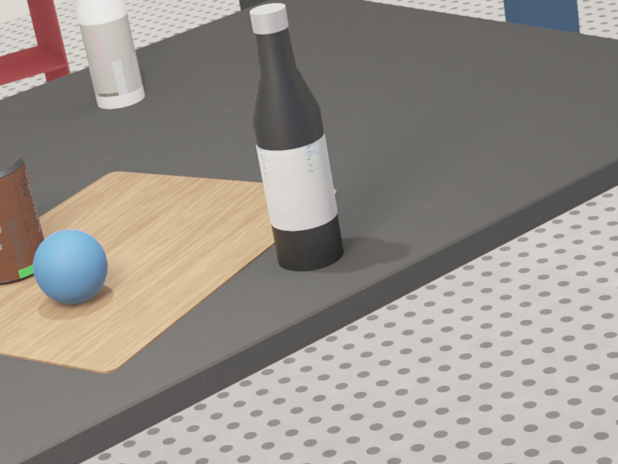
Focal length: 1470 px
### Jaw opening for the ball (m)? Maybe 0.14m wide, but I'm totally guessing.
0.06m.

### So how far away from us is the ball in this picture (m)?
1.28m.

